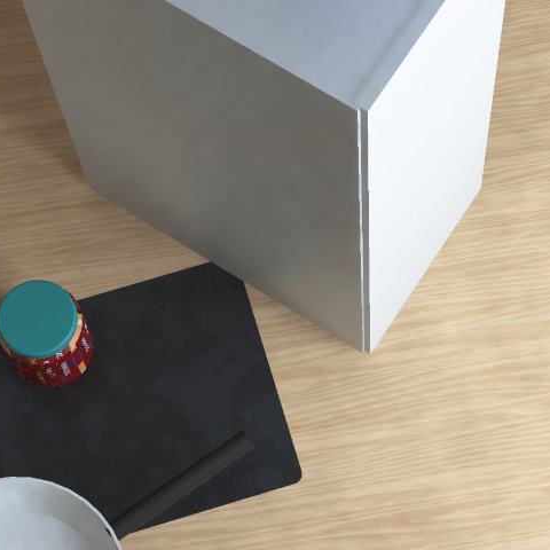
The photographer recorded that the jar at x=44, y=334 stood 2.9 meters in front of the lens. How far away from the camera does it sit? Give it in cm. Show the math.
Distance = 290.0 cm (your figure)
So the depth is 290.0 cm.
